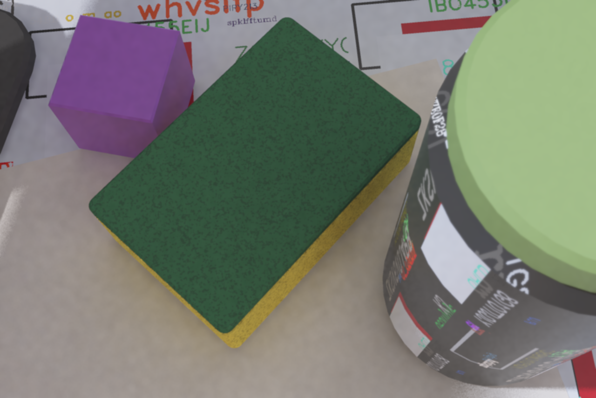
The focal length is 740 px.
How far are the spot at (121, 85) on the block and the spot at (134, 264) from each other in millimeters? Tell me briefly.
About 73 mm.
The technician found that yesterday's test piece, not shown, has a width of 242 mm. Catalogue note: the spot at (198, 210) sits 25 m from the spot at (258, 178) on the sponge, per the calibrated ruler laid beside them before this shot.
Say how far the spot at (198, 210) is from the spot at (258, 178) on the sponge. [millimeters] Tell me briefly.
That 25 m doesn't fit this picture. I'd estimate 25 mm.
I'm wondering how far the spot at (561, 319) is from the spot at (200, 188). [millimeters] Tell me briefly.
Looks like 146 mm.
